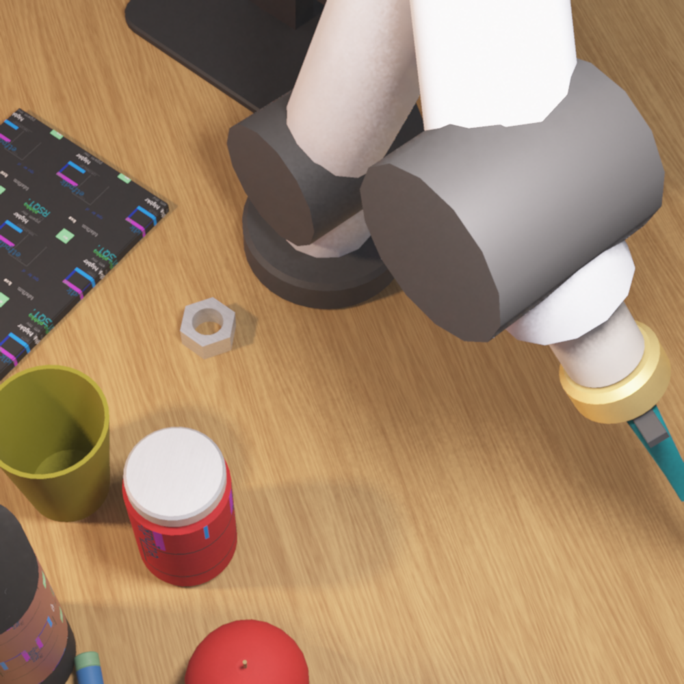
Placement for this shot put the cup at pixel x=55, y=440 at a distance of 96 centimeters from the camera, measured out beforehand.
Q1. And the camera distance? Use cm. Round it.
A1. The distance between the lens and the cup at pixel x=55, y=440 is 96 centimeters.

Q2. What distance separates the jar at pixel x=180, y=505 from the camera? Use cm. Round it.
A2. Relative to the camera, the jar at pixel x=180, y=505 sits at a depth of 83 centimeters.

